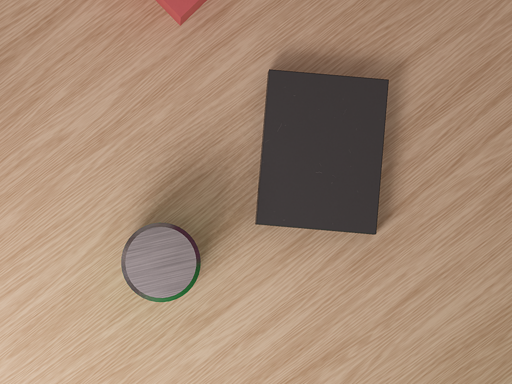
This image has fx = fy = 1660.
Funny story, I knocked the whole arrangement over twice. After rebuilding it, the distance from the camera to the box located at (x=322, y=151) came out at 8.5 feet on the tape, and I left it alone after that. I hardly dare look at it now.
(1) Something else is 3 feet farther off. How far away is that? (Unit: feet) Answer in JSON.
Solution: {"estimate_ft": 11.5}
